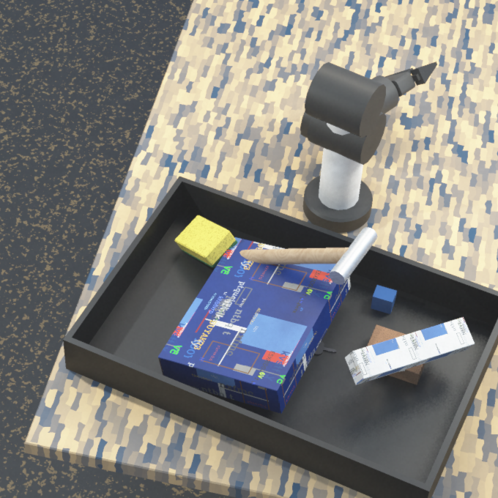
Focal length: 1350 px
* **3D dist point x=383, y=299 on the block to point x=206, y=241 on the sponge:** 1 foot
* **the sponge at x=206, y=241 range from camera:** 7 feet
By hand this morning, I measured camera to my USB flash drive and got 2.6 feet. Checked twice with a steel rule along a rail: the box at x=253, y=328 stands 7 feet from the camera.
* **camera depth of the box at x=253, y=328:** 7 feet
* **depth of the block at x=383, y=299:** 7 feet
